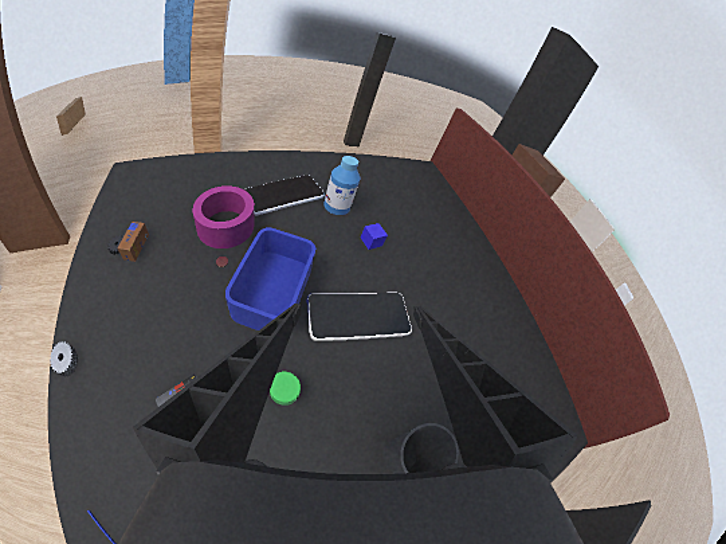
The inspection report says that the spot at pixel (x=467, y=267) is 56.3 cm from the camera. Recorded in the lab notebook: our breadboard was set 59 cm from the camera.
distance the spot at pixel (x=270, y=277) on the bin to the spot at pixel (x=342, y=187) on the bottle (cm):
20.6
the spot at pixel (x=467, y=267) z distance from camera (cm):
56.3
